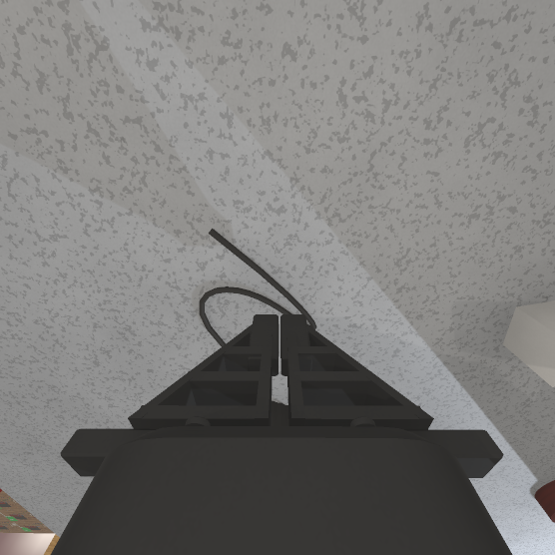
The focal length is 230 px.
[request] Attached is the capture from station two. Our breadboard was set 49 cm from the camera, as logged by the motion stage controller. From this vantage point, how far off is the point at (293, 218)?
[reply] 10 cm
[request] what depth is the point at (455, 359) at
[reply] 14.4 cm
